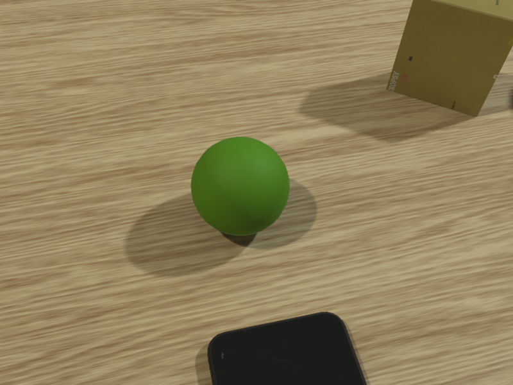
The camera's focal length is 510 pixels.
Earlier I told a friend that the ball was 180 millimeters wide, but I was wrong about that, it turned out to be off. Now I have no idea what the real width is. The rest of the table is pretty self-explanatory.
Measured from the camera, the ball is 266 millimeters away.
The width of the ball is 54 millimeters.
